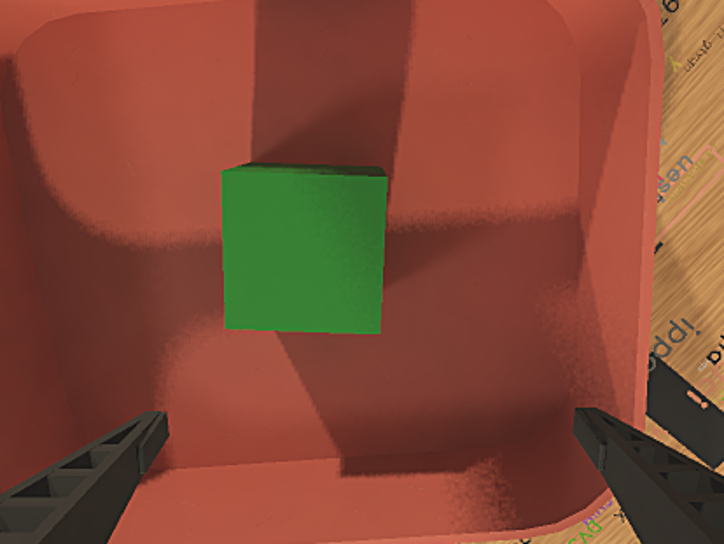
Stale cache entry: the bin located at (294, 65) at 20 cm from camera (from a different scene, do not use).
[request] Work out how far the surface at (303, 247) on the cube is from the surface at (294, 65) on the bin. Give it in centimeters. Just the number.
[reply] 8.7
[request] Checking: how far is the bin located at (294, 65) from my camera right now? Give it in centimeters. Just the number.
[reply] 24.7
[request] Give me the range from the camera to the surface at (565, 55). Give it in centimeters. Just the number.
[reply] 24.6
